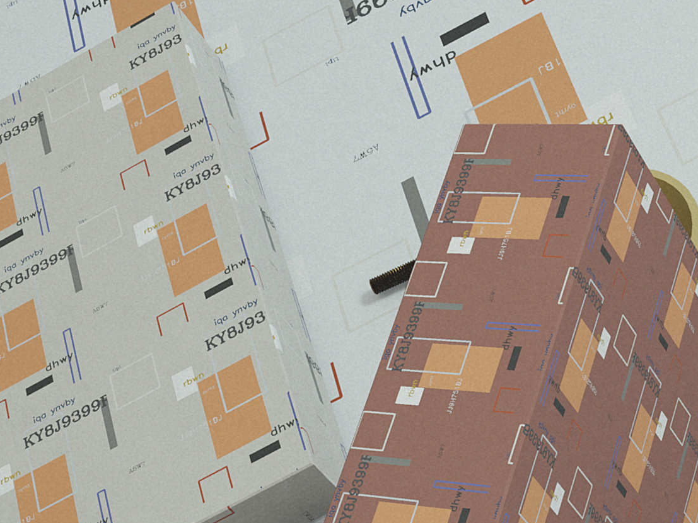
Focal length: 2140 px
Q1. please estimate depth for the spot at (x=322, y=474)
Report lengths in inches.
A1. 33.9 inches

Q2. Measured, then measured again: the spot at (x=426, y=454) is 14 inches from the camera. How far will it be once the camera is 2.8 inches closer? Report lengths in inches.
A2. 11.2 inches

